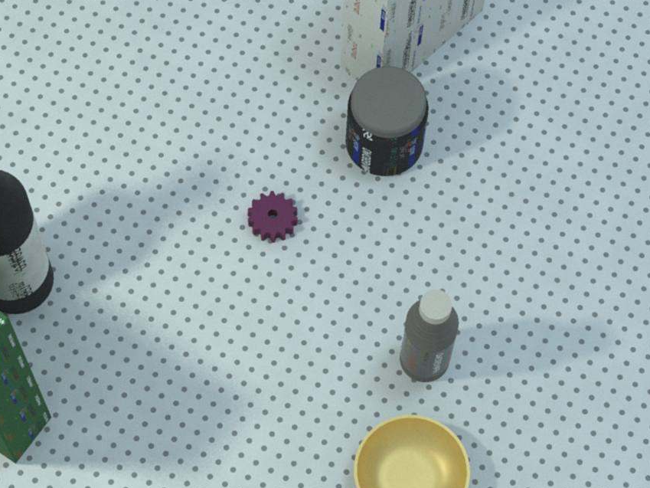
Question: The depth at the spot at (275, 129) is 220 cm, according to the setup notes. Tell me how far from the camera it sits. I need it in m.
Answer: 2.2 metres

